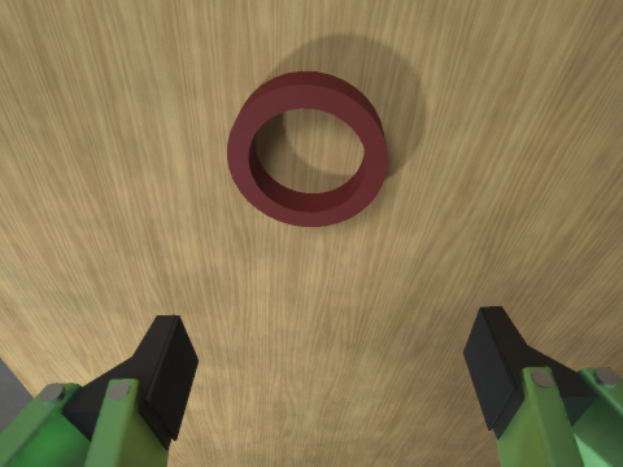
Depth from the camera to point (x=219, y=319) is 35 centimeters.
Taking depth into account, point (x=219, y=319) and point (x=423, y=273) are 19 centimeters apart.
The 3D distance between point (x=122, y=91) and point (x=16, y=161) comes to 10 centimeters.
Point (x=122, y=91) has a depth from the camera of 22 centimeters.
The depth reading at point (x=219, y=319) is 35 centimeters.
